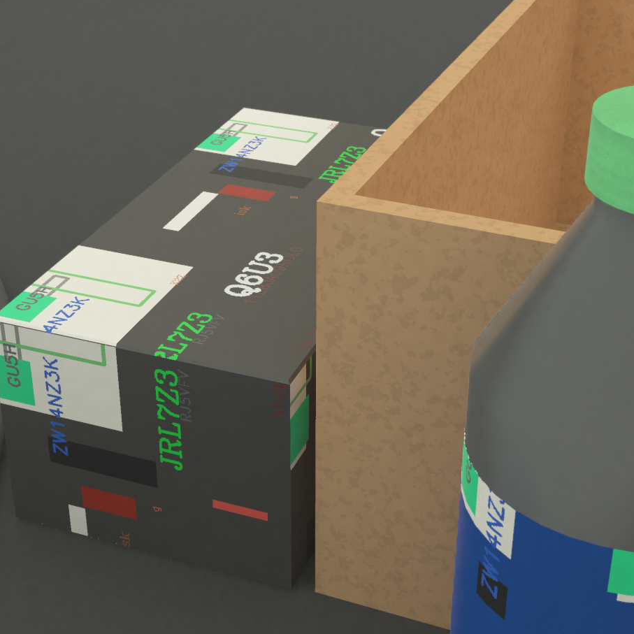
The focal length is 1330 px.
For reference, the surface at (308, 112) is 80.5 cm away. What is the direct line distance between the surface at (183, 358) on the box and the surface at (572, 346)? 16.5 cm
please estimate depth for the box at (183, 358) 40.6 cm
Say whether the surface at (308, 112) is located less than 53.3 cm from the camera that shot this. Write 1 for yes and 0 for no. 0
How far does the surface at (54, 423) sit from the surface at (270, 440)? 7.8 cm
